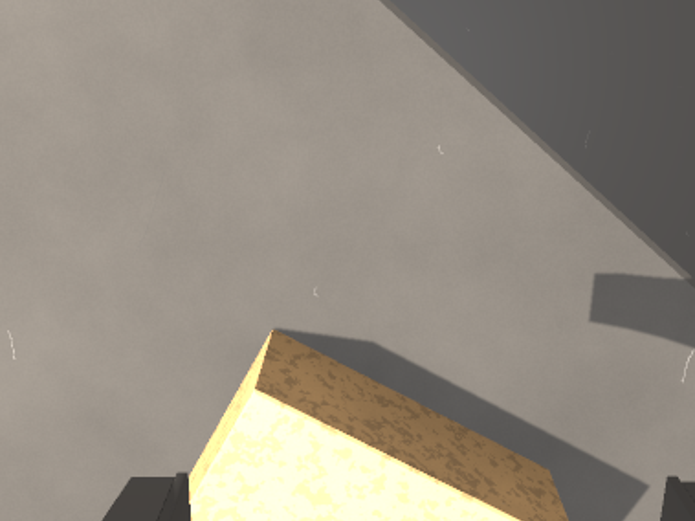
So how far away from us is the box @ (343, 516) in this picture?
Approximately 218 millimetres.
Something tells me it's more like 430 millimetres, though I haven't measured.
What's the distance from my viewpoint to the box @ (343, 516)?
The box @ (343, 516) sits about 218 millimetres away.
